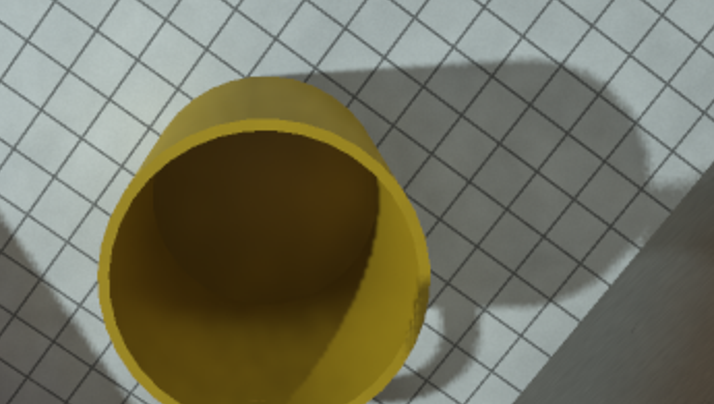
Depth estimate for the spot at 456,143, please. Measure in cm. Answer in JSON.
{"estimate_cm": 33}
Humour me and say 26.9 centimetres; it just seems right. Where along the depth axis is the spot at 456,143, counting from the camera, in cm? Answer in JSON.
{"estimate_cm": 33}
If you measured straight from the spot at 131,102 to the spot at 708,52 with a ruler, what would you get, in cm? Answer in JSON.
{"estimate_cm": 20.8}
